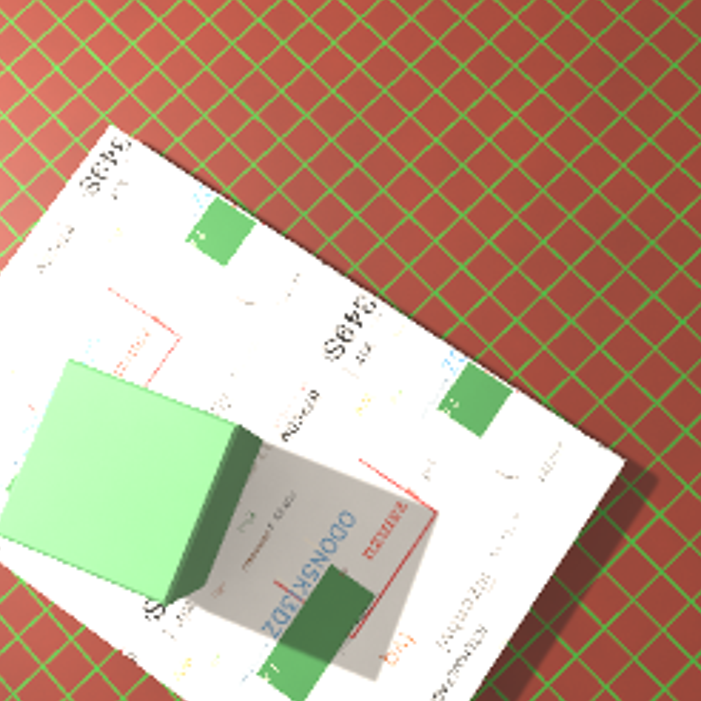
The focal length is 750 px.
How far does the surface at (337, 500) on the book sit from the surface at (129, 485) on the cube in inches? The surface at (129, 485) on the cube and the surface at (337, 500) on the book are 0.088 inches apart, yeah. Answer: It looks closer to 3.2 inches, so I'd double-check that 0.088 inches.
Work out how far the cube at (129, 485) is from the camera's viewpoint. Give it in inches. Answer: roughly 8.3 inches
